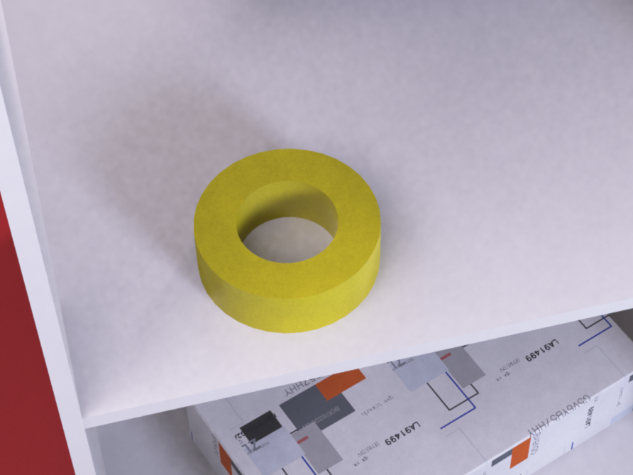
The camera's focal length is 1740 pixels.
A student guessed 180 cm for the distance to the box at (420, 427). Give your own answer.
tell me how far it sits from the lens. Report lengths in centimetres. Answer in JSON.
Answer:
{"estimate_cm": 72}
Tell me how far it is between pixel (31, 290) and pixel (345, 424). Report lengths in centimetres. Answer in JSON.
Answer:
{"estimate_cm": 27.7}
